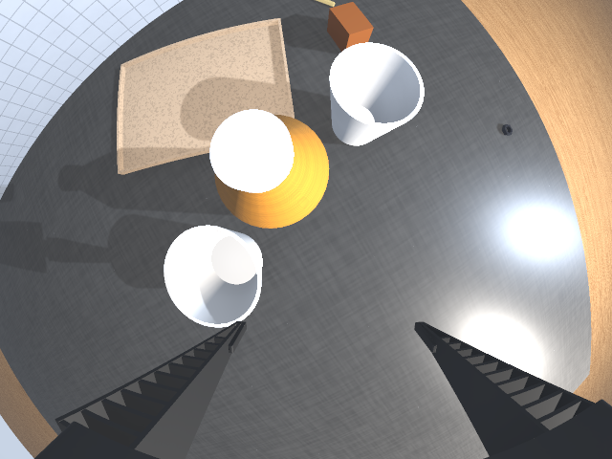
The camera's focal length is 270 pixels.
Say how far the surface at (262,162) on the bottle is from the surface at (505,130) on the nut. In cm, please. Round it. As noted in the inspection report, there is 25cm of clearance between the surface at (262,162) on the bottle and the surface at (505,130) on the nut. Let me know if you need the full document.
25cm.

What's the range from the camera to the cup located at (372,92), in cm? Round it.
About 17cm.

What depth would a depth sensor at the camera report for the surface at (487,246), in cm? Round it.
About 21cm.

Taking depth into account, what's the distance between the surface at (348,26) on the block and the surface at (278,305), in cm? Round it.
About 23cm.

